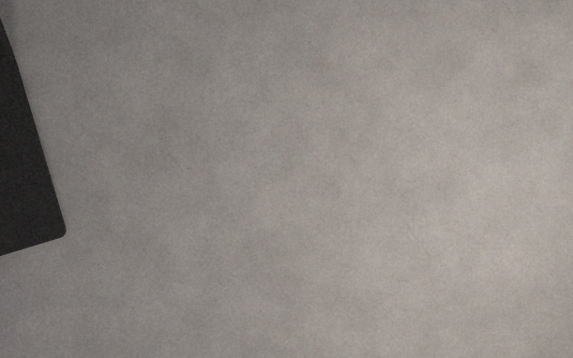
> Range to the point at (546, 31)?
2.56 m
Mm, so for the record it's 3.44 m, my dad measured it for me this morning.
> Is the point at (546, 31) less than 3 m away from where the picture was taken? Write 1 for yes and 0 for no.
0
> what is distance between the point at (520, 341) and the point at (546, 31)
0.53 m
